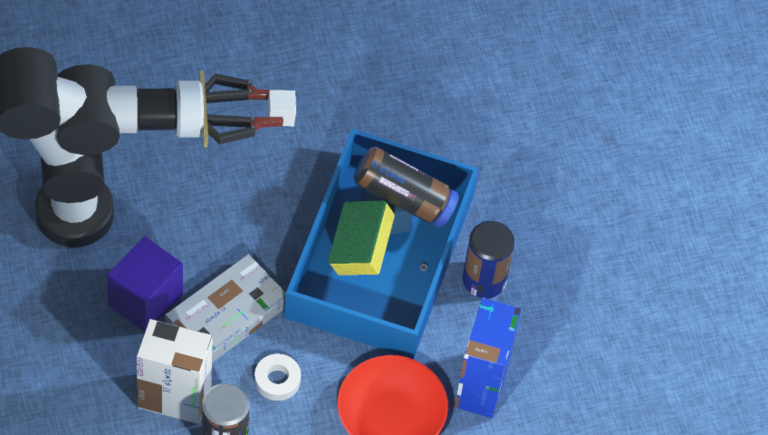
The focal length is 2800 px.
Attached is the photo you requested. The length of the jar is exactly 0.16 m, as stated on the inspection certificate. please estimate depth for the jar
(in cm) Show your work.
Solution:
Actual span ≈ 16.0 cm (from the question)
Endpoints: (359, 162), (452, 212)
Apparent span = sqrt((452 - 359)^2 + (212 - 162)^2) = 106 px
Distance = focal length * actual span / apparent span = 2800 * 16.0 / 106 = 422.6 cm
